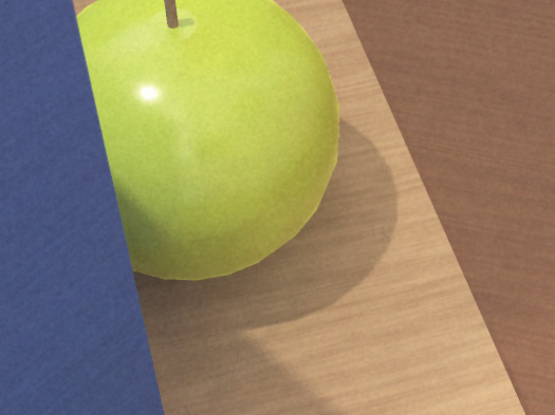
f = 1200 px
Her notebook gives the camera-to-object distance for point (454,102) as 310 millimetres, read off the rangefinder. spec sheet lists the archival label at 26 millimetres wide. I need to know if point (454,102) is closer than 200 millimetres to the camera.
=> No
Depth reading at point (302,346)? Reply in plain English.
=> 265 millimetres.
